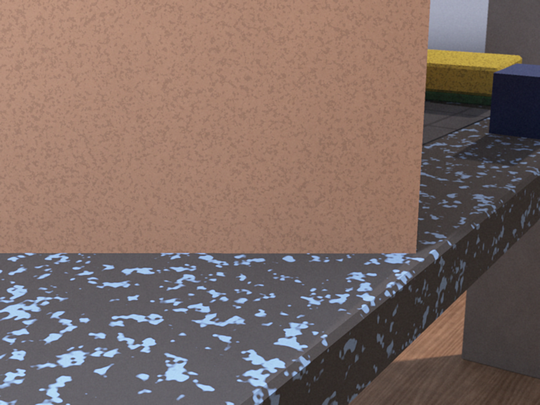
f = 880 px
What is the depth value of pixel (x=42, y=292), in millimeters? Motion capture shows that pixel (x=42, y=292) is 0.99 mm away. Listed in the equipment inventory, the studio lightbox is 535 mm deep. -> About 282 mm, going by the photo. Is 0.99 mm a typo?
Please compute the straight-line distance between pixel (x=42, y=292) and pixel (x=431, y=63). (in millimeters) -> 373 mm.
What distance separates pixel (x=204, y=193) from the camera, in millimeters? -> 310 mm.
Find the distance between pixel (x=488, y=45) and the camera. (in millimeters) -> 1983 mm.
